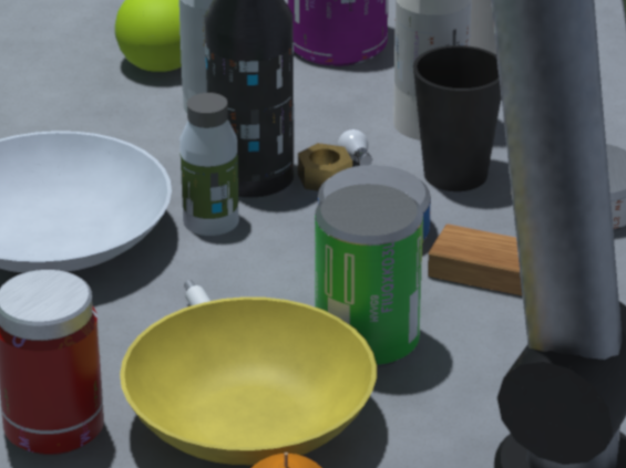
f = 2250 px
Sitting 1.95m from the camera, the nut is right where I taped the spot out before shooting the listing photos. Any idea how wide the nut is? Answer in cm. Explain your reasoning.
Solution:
Distance from the camera = 195.0 cm (as stated)
Edge pixels: (299, 176), (347, 152)
Size in the image = sqrt((347 - 299)^2 + (176 - 152)^2) = 54 px
True size = distance from the camera * size in the image / focal length = 195.0 * 54 / 2250 = 4.7 cm
